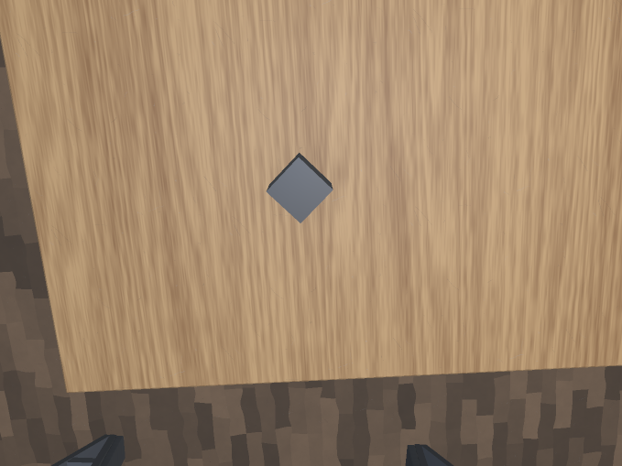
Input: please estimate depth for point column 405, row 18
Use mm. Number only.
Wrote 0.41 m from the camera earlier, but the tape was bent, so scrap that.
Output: 432
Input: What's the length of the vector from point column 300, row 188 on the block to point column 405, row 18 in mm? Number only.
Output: 158
